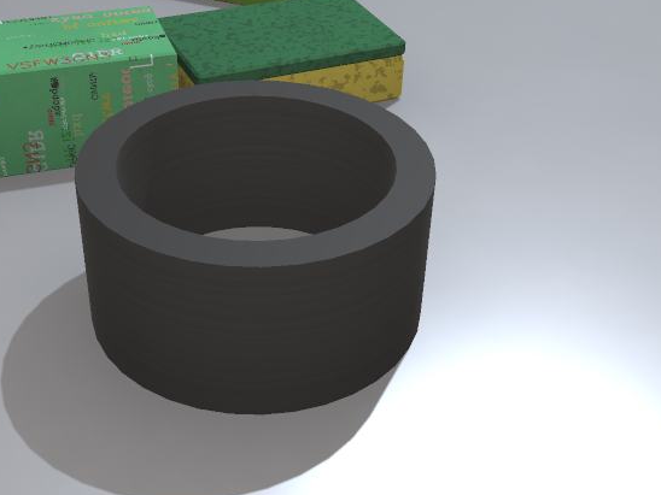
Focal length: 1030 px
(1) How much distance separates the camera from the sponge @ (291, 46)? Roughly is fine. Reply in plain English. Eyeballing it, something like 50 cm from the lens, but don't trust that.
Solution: Around 39 cm.
